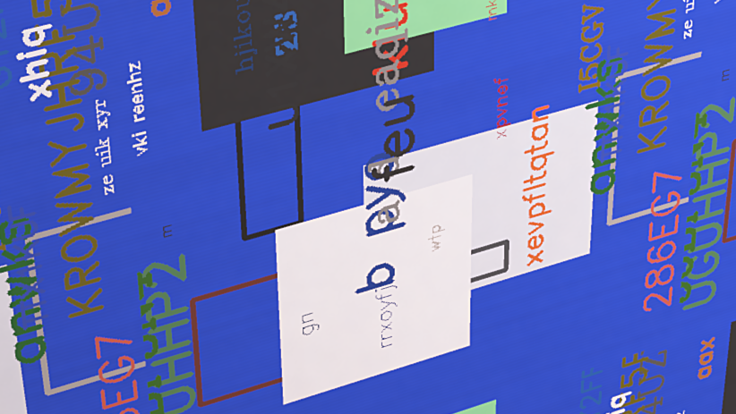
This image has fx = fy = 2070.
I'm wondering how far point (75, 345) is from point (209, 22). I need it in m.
0.057 m

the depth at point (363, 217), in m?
0.341 m

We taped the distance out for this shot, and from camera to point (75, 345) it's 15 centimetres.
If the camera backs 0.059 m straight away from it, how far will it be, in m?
0.209 m

